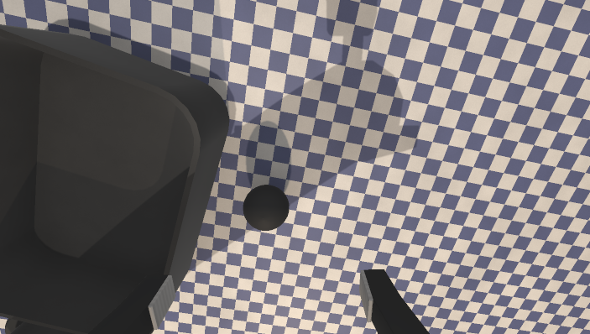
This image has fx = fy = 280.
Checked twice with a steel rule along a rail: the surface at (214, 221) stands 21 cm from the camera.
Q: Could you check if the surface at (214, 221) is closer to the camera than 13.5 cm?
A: no
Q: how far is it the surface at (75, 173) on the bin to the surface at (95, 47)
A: approx. 9 cm
